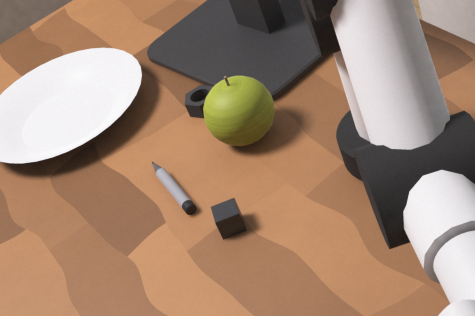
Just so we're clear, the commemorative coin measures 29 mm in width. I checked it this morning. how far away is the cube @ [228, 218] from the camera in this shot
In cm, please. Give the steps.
Actual size: about 2.4 cm
Endpoints: (215, 223), (241, 213)
Size in the image = sqrt((241 - 215)^2 + (223 - 213)^2) = 28 px
Focal length: about 890 px
Distance from the camera = focal length * actual size / size in the image = 890 * 2.4 / 28 = 76.3 cm
